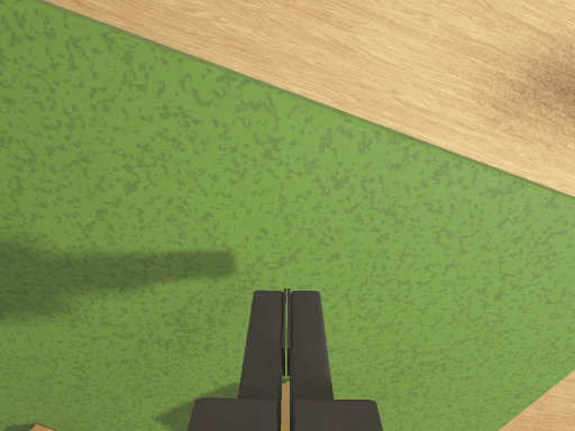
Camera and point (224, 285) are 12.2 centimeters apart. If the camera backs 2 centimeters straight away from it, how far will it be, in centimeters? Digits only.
14.2
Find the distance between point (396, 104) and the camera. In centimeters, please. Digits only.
56.2
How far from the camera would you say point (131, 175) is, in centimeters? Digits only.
9.8
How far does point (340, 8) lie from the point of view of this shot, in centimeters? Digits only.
48.8
